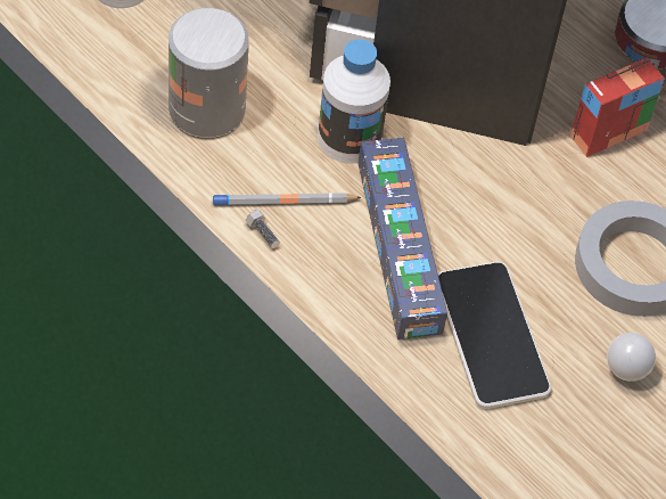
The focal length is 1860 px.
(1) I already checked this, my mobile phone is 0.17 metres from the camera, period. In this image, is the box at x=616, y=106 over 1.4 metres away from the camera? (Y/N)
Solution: Y.
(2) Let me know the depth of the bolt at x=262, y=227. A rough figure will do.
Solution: 1.7 metres.
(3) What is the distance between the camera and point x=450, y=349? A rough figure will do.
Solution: 1.7 metres.
